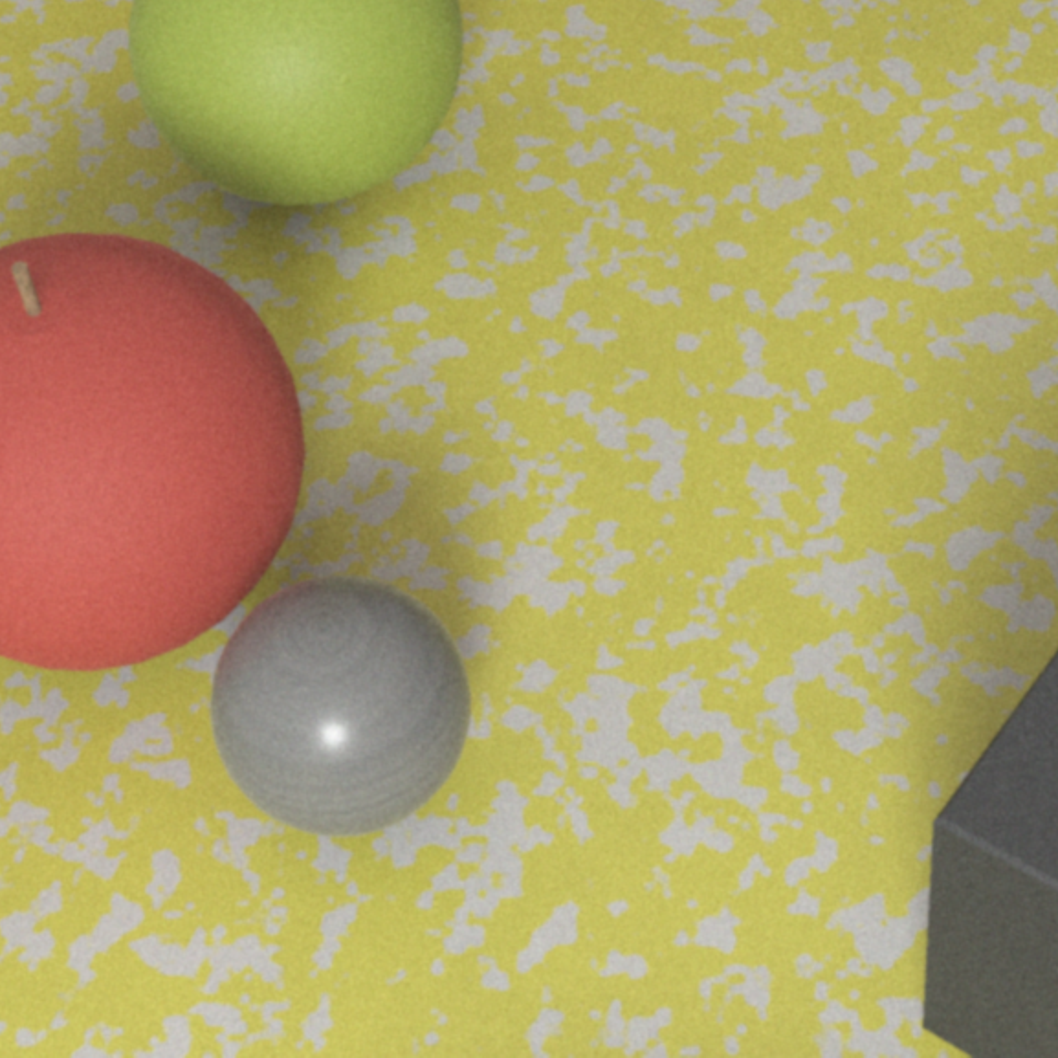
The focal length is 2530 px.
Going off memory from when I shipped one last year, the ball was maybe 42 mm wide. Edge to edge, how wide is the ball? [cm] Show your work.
Distance ≈ 40.7 cm
Opposite edges: (247, 798), (433, 612)
Size in the image = √((433 - 247)² + (798 - 612)²) = 263 px
True size = distance × size in the image / focal length = 40.7 × 263 / 2530 = 4.2 cm
